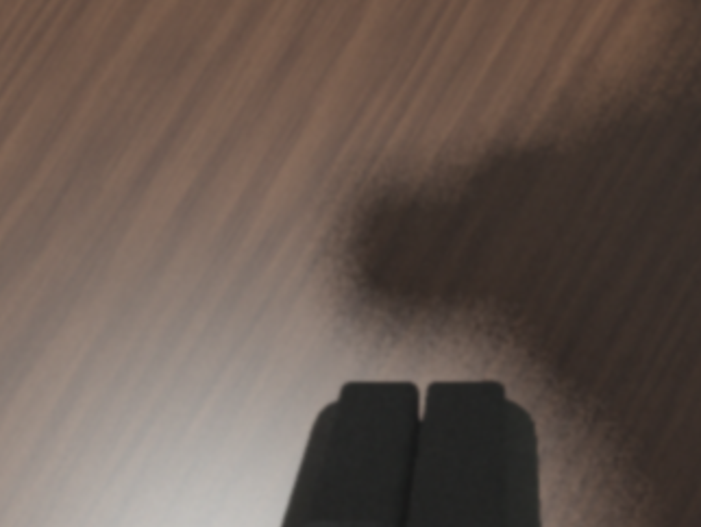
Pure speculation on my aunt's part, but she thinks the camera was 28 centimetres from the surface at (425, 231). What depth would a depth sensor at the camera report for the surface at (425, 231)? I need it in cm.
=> 23.8
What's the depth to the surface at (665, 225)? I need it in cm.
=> 23.4
